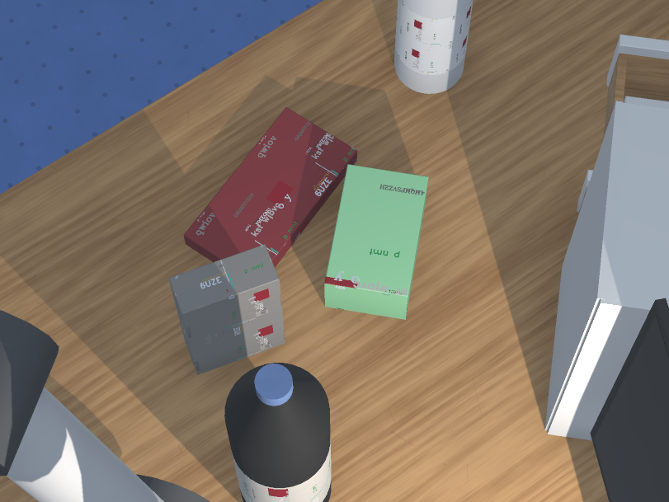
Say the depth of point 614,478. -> about 4.5 ft
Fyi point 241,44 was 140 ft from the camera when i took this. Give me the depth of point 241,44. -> I think there's been a mix-up: it looks like 8.4 ft, not 140 ft.
